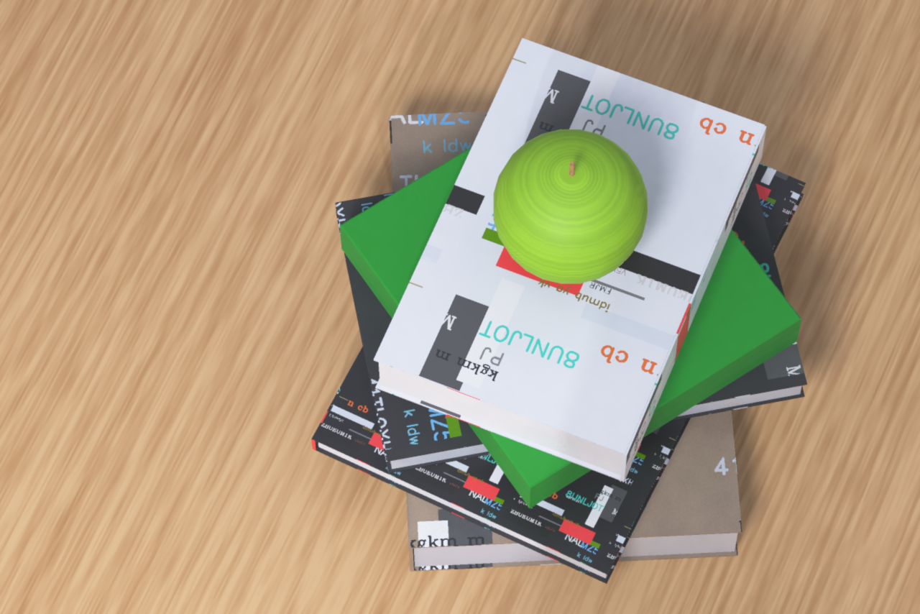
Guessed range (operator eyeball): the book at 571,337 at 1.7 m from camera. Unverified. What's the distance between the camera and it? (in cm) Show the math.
Actual size ≈ 12.9 cm
Endpoints: (446, 203), (696, 310)
Apparent size = √((696 − 446)² + (310 − 203)²) = 272 px
Focal length ≈ 3570 px
Distance from the camera = focal length × actual size ÷ apparent size = 3570 × 12.9 ÷ 272 = 169.3 cm
